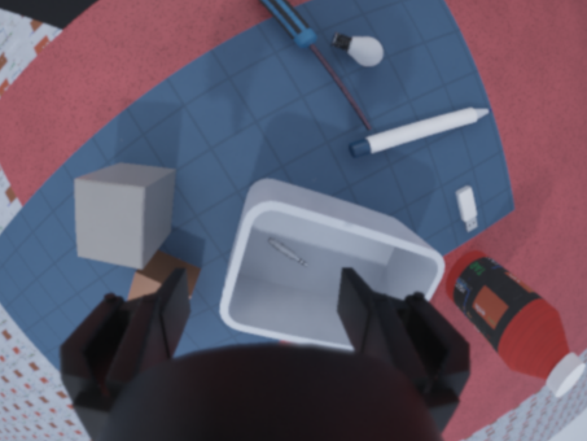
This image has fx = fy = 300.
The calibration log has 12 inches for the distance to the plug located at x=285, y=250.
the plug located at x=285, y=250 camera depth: 12 inches.
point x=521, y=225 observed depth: 14 inches.
